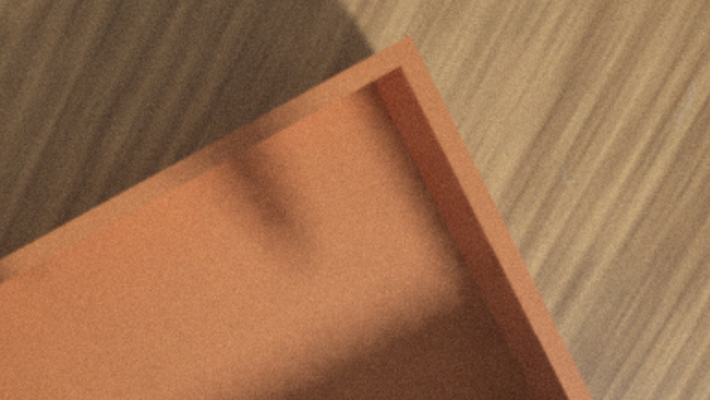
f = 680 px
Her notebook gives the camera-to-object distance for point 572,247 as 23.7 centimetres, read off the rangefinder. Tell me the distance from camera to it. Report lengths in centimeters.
23.7
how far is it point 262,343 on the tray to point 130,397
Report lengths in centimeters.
4.7
